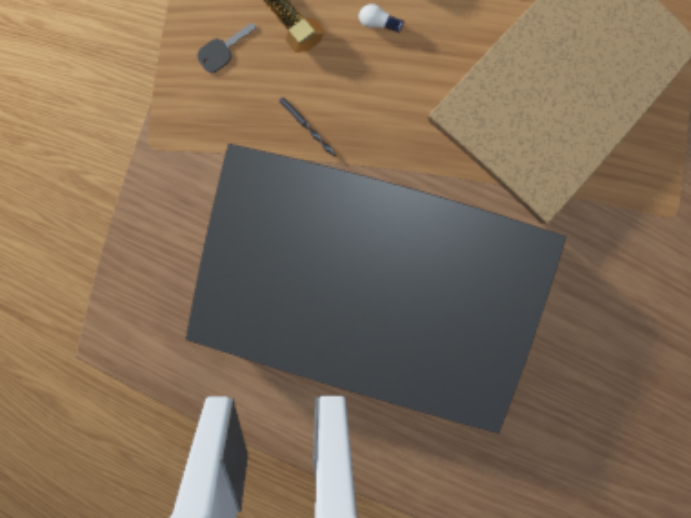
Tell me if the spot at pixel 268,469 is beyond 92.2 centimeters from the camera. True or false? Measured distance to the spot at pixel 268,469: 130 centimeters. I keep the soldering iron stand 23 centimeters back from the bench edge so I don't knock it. true
